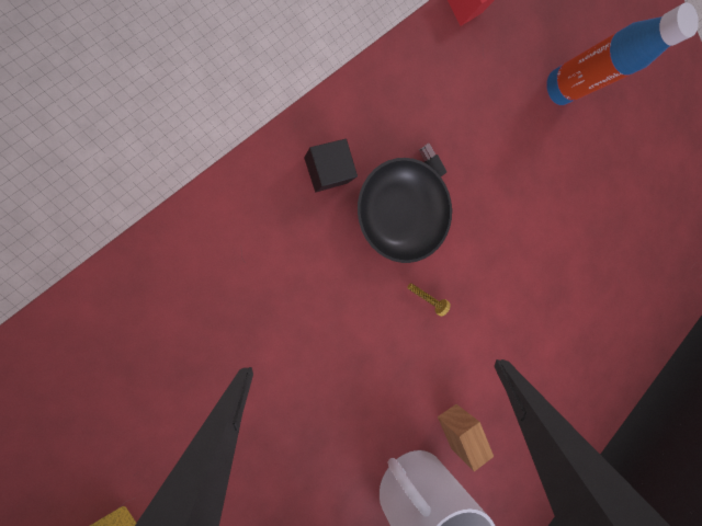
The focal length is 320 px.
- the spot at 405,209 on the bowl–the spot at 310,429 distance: 25 cm.
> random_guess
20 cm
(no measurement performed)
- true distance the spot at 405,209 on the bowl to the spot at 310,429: 25 cm.
